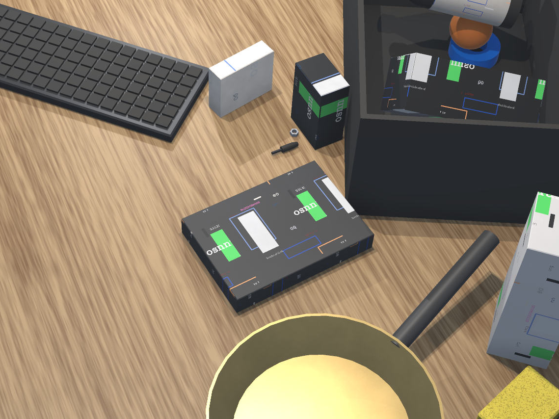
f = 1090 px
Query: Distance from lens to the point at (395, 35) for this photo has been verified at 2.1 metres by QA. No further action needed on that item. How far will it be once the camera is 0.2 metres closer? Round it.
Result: 1.9 metres.
